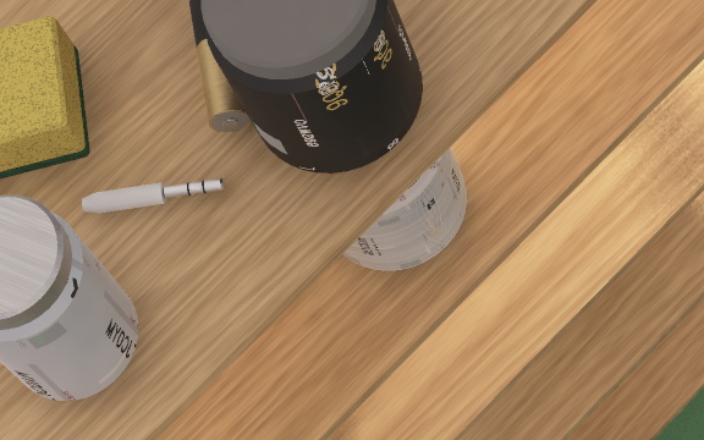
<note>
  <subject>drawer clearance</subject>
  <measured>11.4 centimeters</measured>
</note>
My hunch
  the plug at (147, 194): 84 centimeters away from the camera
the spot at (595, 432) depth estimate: 153.2 centimeters
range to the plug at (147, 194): 100 centimeters
